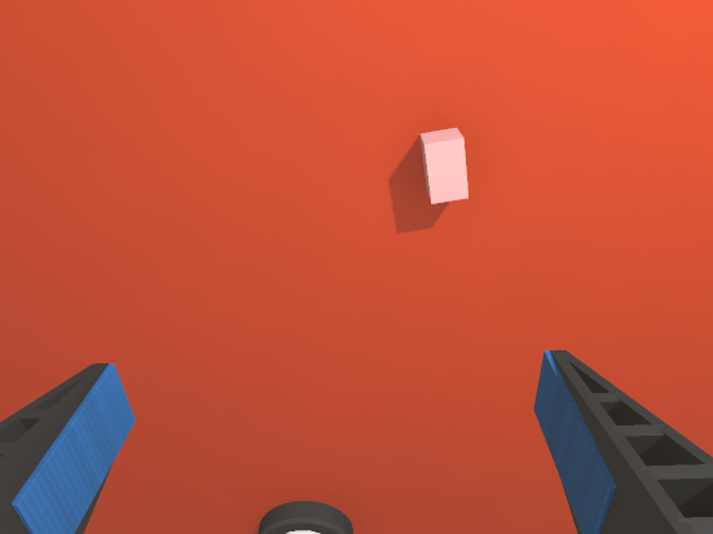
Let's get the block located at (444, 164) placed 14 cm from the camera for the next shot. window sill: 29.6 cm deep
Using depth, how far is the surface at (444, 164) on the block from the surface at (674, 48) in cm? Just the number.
14.1
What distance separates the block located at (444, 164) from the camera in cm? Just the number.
27.8
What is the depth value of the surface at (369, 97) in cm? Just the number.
28.6
